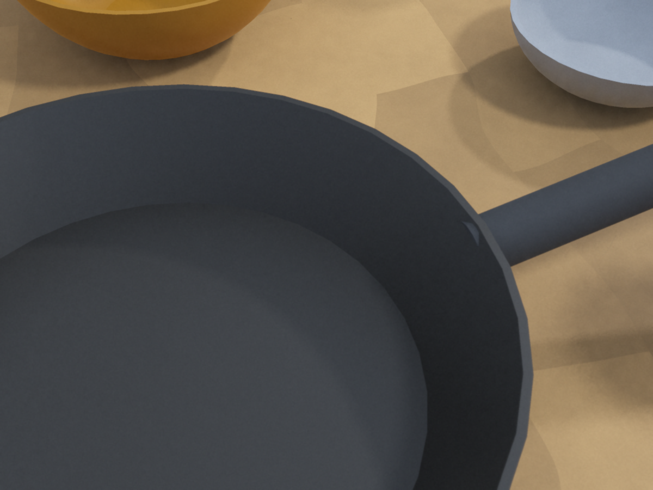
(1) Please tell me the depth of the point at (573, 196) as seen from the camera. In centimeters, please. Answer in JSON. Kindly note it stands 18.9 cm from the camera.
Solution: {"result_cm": 18.9}
